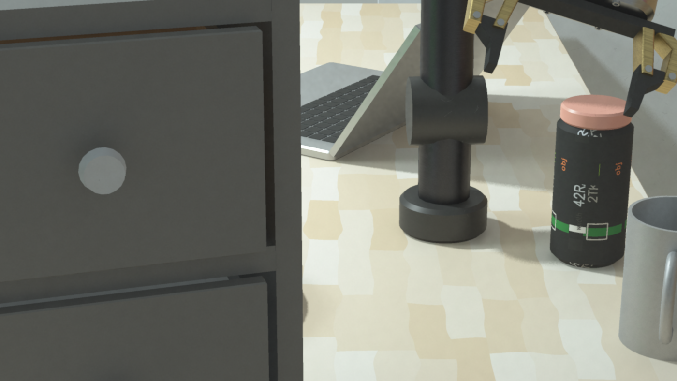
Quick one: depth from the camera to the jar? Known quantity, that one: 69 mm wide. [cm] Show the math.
Real span = 6.9 cm (given)
Edges: (554, 178), (629, 183)
Span in pixels = √((629 - 554)² + (183 - 178)²) = 75 px
Focal length ≈ 1420 px
Distance = focal length × real span / span in pixels = 1420 × 6.9 / 75 = 130.6 cm
